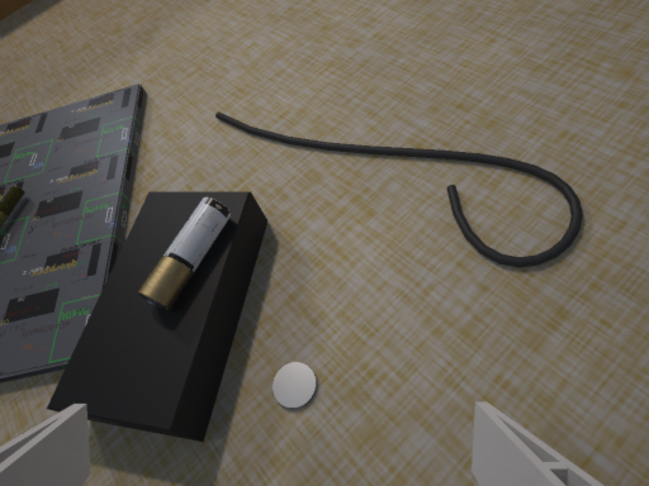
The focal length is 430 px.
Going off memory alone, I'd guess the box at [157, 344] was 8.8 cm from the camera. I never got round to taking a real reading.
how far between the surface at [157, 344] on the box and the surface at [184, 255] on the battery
3.7 cm
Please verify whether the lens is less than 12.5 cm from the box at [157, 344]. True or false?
false
